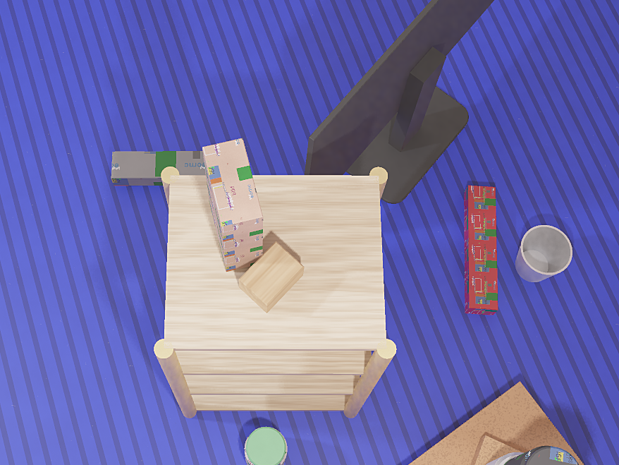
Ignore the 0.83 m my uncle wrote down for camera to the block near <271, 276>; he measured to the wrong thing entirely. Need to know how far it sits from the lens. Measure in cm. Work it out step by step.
True size ≈ 6.4 cm
Opposite edges: (251, 298), (291, 255)
Size in pixels = √((291 − 251)² + (298 − 255)²) = 59 px
Focal length ≈ 1060 px
Distance from the camera = focal length × true size / size in pixels = 1060 × 6.4 / 59 = 115.0 cm
